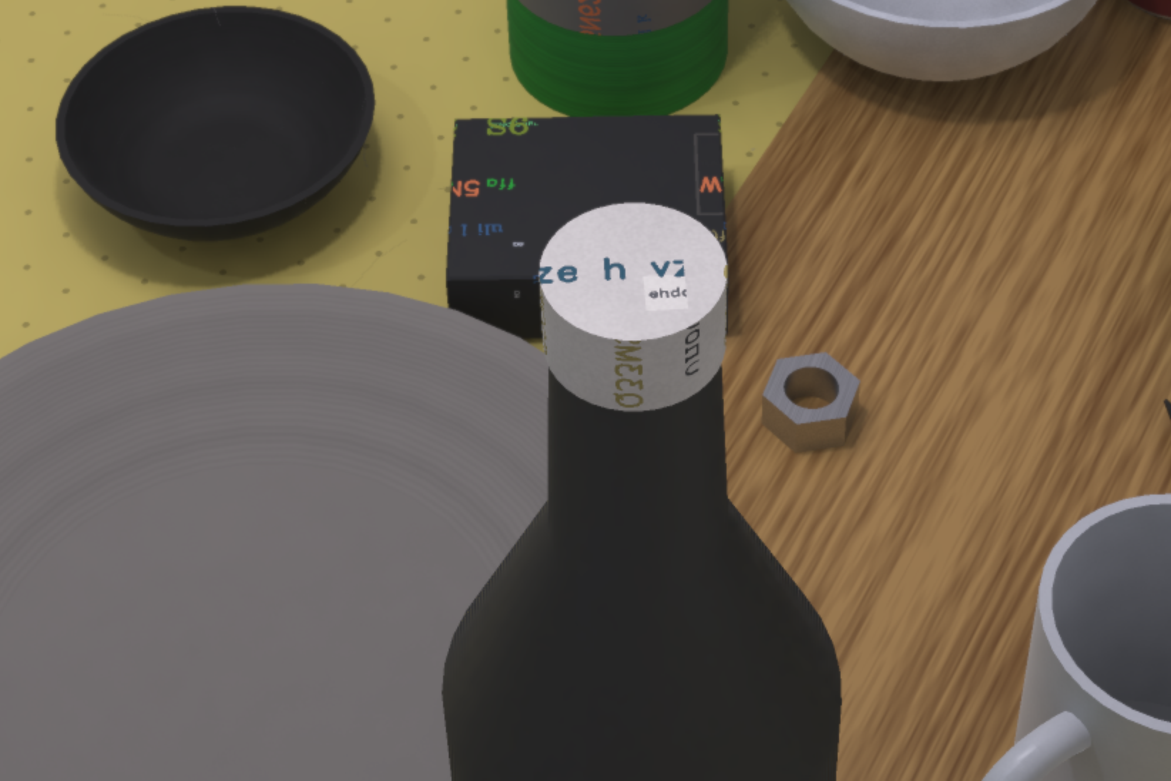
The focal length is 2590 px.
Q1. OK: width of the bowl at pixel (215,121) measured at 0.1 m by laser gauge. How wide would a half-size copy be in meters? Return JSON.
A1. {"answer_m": 0.05}

